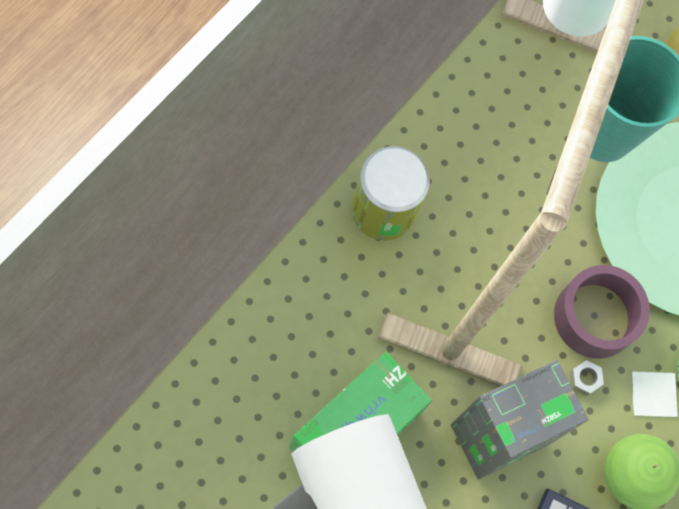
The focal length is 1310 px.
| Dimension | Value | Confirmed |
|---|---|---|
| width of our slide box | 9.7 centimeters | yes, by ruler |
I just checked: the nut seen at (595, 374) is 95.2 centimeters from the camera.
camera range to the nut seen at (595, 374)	95.2 centimeters.
